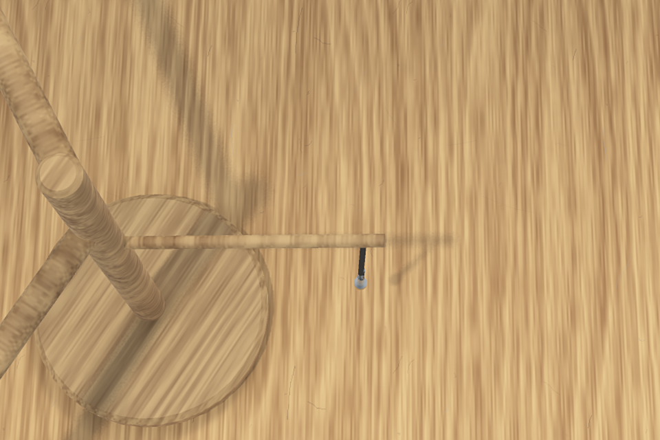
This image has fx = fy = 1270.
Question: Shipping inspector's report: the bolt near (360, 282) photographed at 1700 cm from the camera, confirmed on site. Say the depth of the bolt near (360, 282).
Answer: It looks closer to 55.2 cm, so I'd double-check that 1700 cm.

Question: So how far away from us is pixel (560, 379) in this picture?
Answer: 62.5 cm

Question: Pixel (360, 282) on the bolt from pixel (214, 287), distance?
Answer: 10 cm

